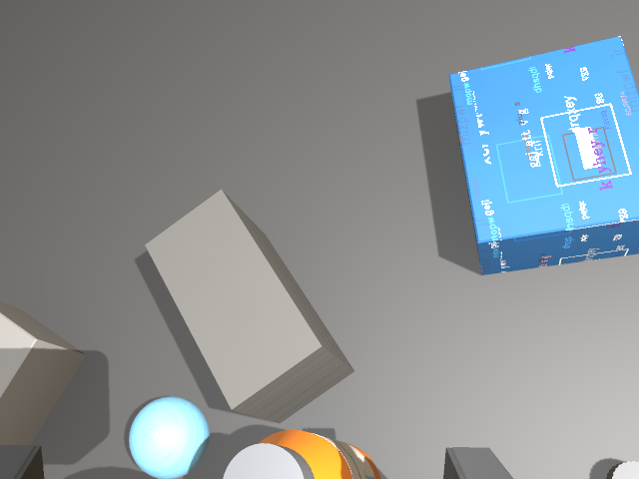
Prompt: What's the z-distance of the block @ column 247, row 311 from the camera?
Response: 10.9in

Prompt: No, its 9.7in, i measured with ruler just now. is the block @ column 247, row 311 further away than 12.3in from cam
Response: no

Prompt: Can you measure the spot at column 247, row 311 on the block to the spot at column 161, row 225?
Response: 4.6in

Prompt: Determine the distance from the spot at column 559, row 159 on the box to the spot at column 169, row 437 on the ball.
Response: 7.6in

